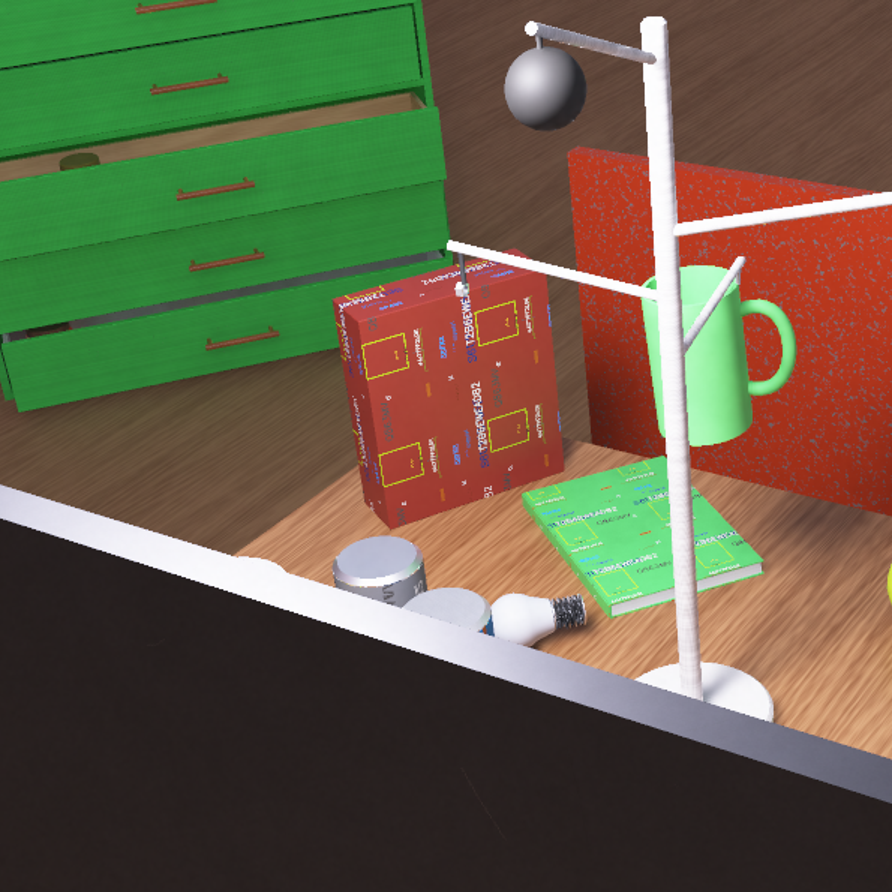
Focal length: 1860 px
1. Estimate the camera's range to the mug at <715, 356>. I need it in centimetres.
about 130.3cm
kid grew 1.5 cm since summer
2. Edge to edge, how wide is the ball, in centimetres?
about 4.2cm
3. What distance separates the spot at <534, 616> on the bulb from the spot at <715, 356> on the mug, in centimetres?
about 26.4cm
